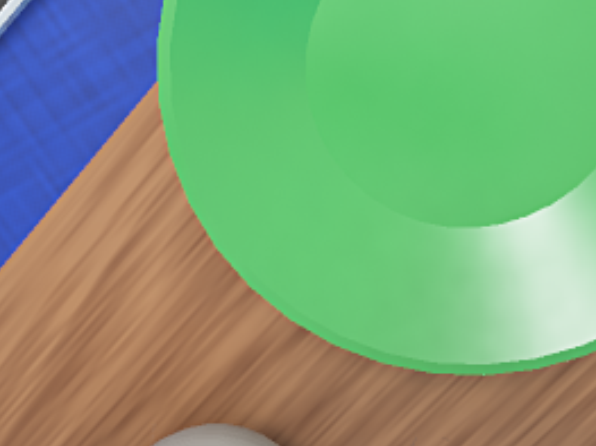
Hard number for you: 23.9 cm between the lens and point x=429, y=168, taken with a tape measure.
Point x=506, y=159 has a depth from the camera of 23.6 cm.
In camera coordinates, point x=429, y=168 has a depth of 23.9 cm.
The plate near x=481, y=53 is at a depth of 22.5 cm.
